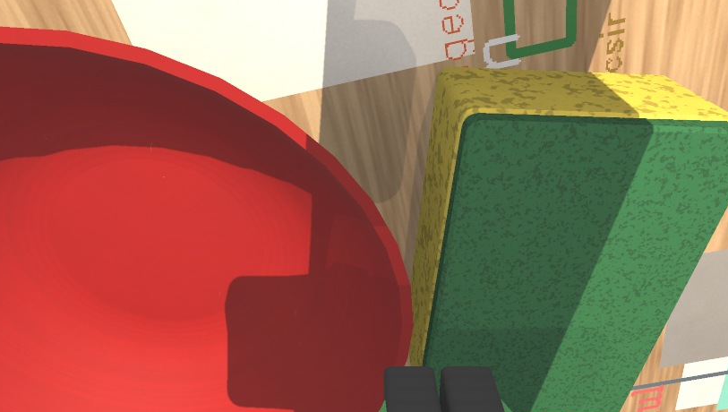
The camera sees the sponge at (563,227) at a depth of 12.1cm.
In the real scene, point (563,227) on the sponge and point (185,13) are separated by 11.1cm, point to point.
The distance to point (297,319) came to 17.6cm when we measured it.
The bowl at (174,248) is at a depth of 16.5cm.
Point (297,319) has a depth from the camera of 17.6cm.
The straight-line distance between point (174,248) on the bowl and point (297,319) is 4.9cm.
